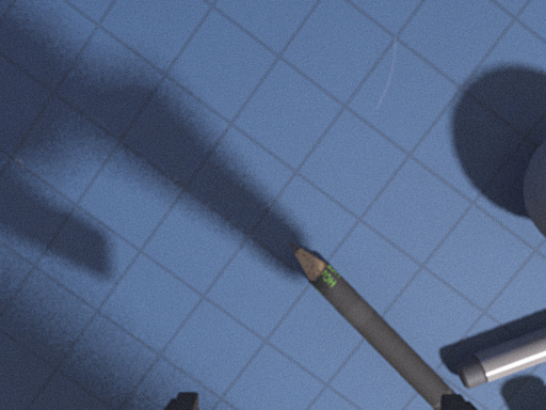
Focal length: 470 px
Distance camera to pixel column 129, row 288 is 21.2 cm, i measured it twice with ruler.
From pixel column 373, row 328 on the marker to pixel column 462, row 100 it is 10.3 cm.
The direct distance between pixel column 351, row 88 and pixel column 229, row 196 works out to 7 cm.
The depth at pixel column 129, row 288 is 21.2 cm.
